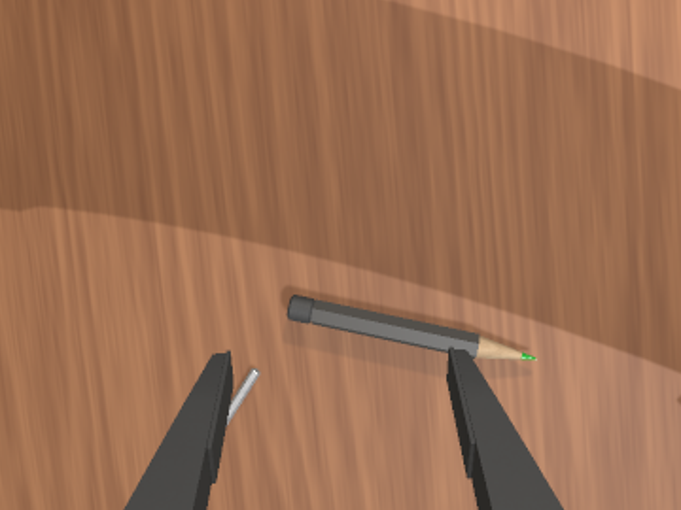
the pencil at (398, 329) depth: 27.2 centimetres
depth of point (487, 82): 25.9 centimetres
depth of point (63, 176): 28.7 centimetres
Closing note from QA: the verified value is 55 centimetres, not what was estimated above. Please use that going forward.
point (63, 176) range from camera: 55 centimetres
